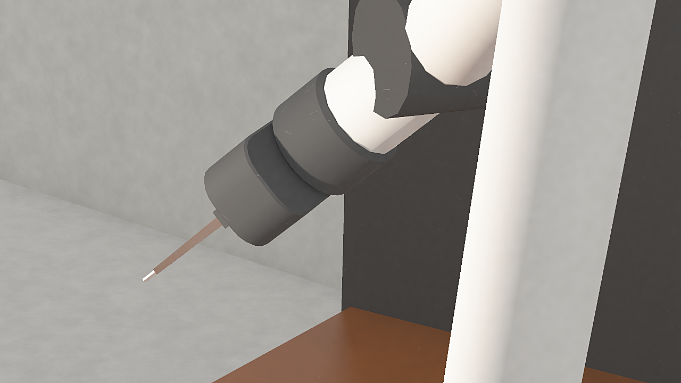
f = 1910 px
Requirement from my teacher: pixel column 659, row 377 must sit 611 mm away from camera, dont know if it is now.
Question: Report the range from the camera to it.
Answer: 1945 mm

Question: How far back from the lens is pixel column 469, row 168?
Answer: 2007 mm

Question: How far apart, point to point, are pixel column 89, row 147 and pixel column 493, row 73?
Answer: 4576 mm

